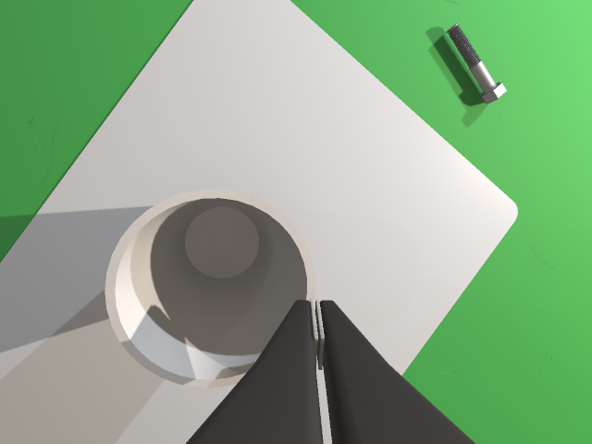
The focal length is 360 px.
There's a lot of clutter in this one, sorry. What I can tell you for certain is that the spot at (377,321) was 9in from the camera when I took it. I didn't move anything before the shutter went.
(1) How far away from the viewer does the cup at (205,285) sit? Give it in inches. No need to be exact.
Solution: 7in
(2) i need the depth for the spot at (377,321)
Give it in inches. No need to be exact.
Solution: 9in
